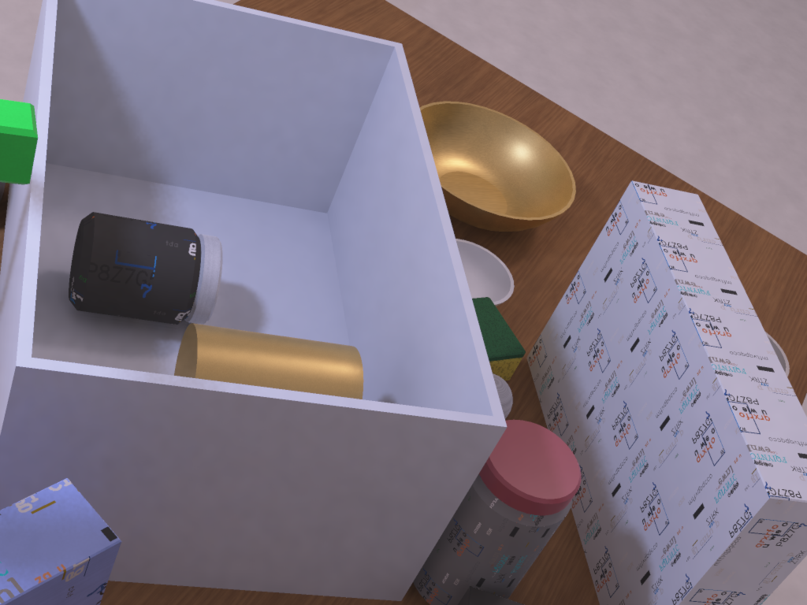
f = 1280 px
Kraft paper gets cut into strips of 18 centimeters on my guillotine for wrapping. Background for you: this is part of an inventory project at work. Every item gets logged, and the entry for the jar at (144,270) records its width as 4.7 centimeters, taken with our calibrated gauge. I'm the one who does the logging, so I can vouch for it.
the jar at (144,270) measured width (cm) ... 4.7
